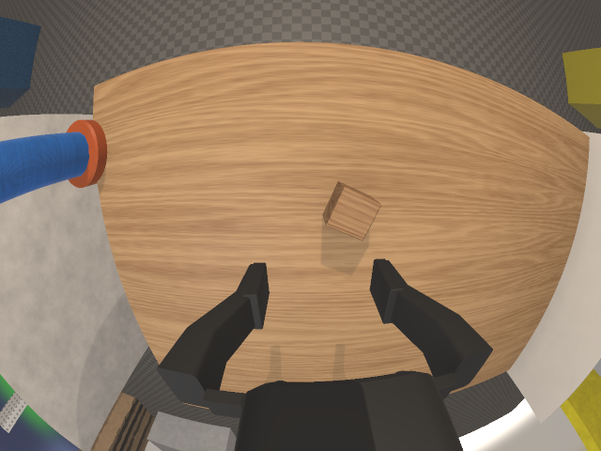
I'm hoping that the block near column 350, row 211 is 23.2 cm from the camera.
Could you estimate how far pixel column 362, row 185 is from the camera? around 23.3 cm
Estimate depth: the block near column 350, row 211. around 20.2 cm
